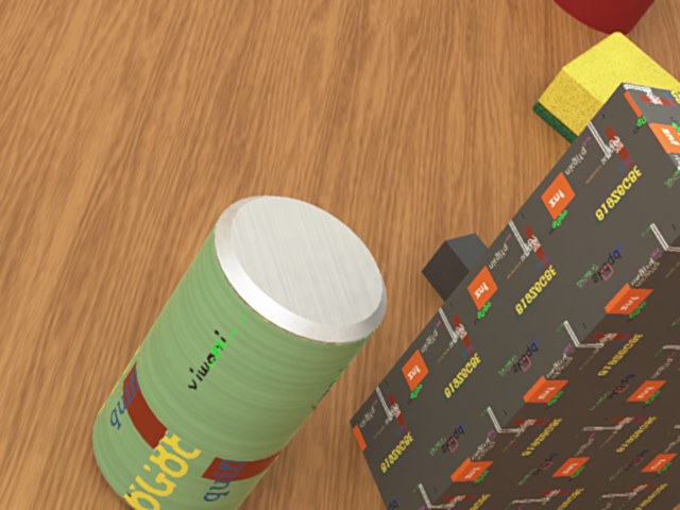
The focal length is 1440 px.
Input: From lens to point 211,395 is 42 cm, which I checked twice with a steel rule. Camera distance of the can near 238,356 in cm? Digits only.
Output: 40.9
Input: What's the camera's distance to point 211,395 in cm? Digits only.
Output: 42
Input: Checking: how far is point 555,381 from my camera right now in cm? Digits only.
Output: 45.3
